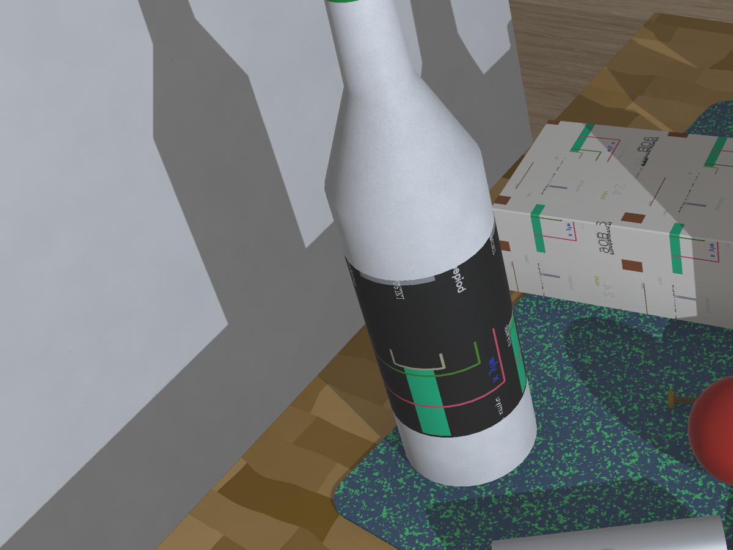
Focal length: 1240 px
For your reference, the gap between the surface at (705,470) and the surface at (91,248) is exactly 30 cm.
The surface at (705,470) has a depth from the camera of 45.7 cm.
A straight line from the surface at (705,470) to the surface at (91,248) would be 30 cm long.
